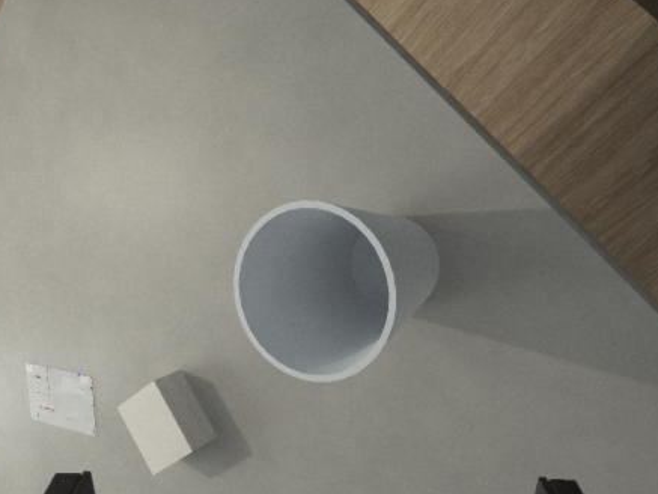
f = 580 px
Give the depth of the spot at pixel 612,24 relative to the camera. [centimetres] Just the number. 95.3
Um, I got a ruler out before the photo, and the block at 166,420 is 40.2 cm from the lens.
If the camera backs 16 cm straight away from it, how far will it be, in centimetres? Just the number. 56.2
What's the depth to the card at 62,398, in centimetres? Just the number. 49.3
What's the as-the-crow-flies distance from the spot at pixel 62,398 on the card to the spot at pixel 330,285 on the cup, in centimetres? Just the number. 30.6
